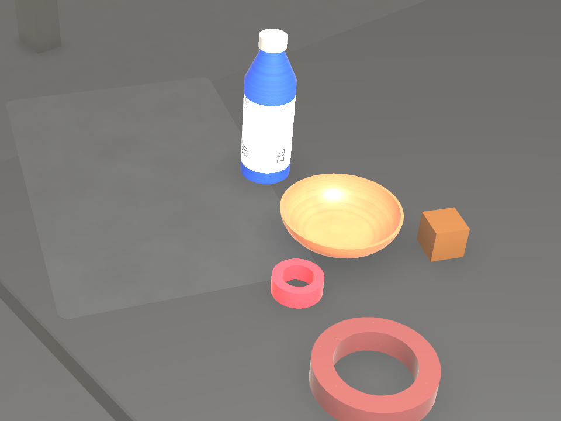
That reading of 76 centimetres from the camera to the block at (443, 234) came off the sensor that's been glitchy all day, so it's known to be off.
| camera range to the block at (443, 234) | 97.1 centimetres |
